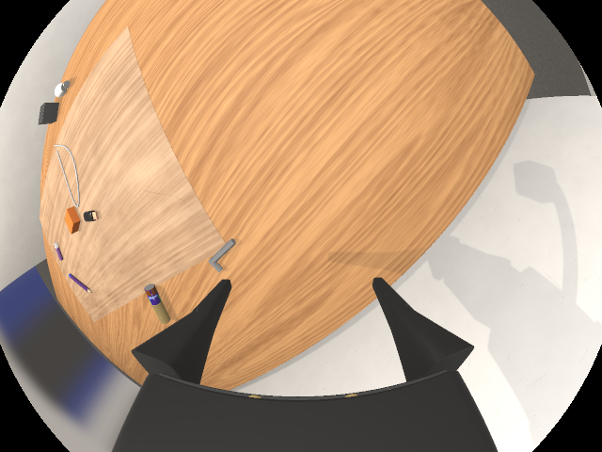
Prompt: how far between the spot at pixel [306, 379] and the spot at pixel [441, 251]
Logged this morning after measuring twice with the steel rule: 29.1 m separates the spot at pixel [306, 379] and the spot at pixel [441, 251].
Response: It looks closer to 29.1 centimetres, so I'd double-check that 29.1 m.

